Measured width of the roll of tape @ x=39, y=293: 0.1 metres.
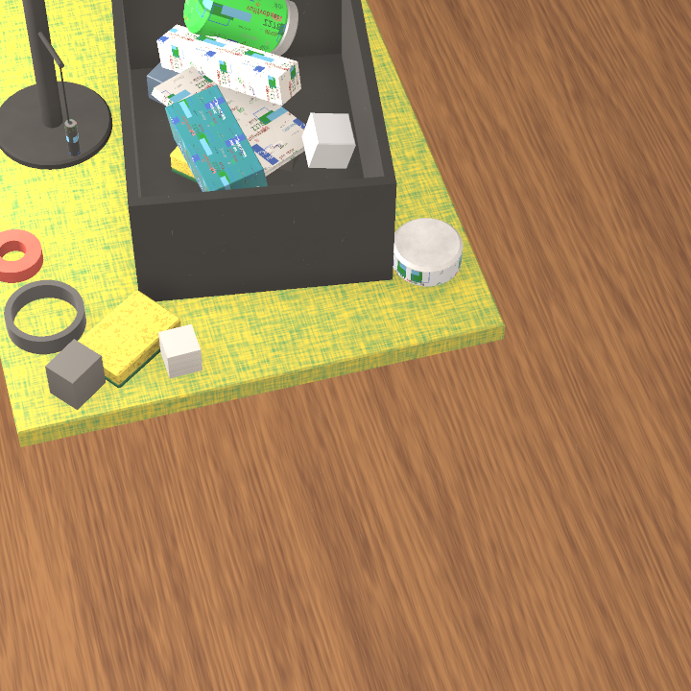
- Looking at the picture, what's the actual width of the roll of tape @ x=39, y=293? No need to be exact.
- 0.1 metres
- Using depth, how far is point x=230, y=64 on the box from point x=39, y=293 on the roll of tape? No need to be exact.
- 0.4 metres
